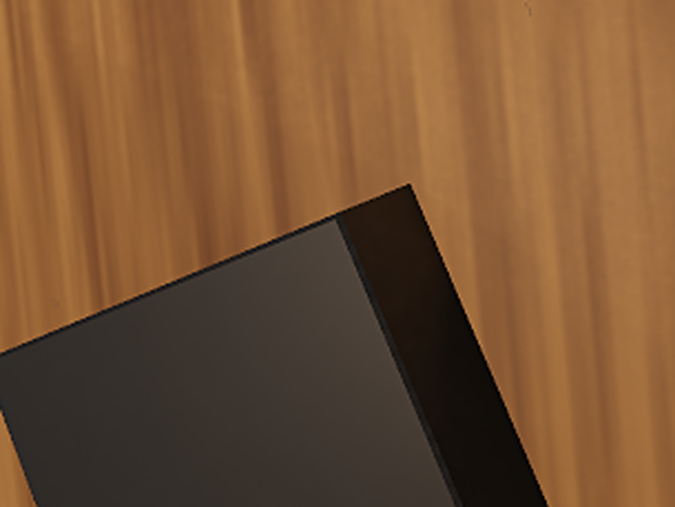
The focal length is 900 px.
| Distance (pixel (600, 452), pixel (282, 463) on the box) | 63 mm |
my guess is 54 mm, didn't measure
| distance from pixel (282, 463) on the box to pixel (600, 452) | 63 mm |
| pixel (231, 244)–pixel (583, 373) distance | 72 mm |
